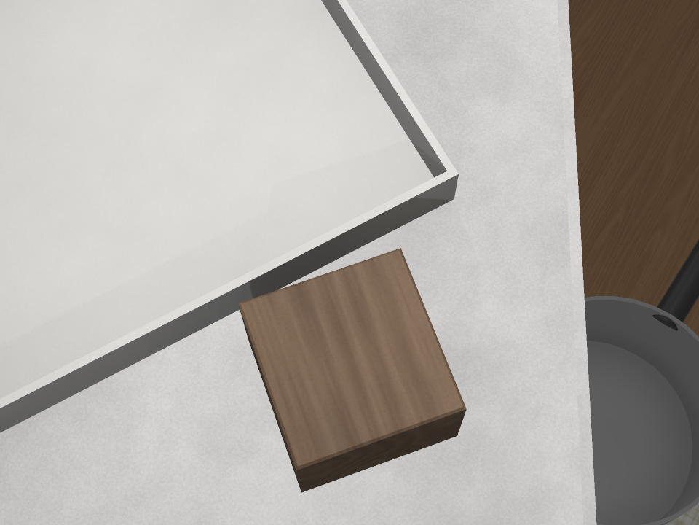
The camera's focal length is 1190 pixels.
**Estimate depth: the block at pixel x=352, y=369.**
34.9 cm

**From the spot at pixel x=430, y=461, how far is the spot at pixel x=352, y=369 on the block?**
4.8 cm

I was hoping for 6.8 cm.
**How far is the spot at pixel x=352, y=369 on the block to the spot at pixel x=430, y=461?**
4.8 cm

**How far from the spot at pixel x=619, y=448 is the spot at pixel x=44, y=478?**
63.4 cm

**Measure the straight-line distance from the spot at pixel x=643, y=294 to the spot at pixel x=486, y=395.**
128.9 cm

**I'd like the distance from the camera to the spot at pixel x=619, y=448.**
92.4 cm

